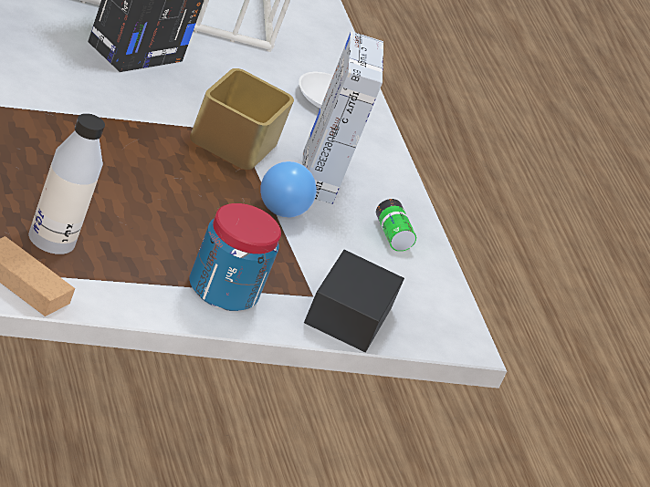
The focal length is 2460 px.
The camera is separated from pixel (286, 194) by 285 centimeters.
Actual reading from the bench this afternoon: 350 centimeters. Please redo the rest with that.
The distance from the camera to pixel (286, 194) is 350 centimeters.
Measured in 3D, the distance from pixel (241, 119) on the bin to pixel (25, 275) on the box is 53 centimeters.
